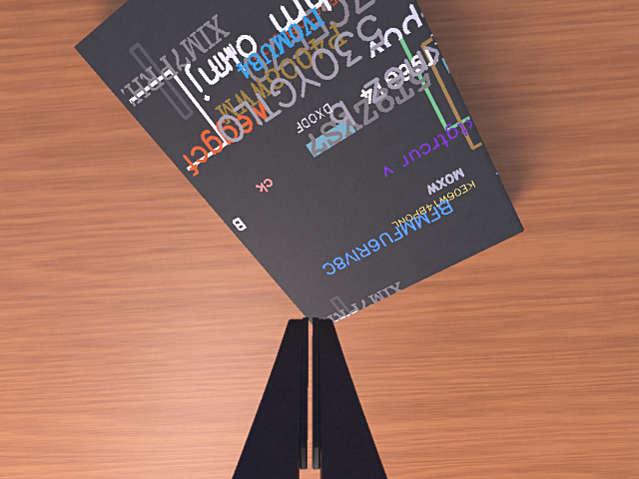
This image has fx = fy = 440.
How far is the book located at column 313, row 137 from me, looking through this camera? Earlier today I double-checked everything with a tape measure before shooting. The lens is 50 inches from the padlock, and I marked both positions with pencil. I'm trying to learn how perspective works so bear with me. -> About 8.8 inches
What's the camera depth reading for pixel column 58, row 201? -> About 10.7 inches
